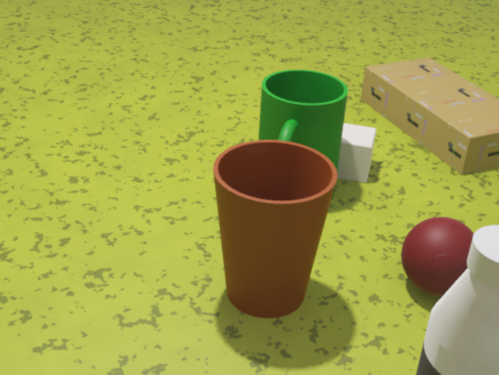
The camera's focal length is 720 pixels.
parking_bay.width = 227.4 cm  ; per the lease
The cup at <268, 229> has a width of 6.9 cm.
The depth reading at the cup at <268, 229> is 44.9 cm.
